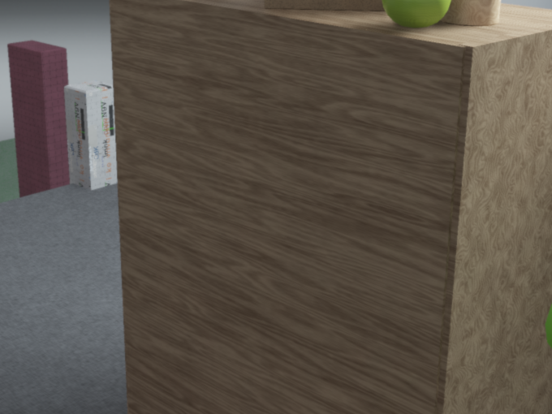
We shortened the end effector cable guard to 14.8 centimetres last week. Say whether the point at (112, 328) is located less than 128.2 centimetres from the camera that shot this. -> No
